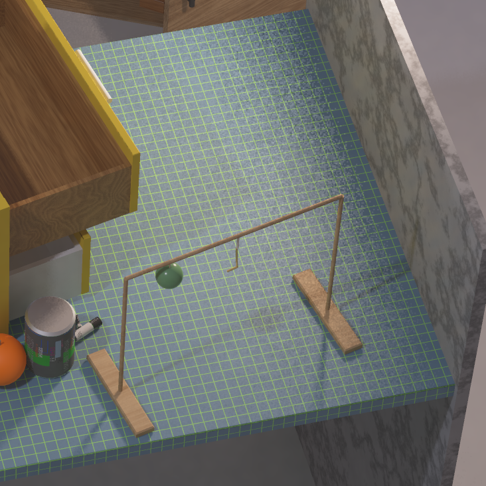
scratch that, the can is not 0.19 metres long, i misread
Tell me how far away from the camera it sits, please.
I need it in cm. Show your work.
Actual size ≈ 12.5 cm
Edges: (50, 296), (50, 378)
Size in the image = 378 - 296 = 82 px
Focal length ≈ 3410 px
Distance = focal length * actual size / size in the image = 3410 * 12.5 / 82 = 519.8 cm
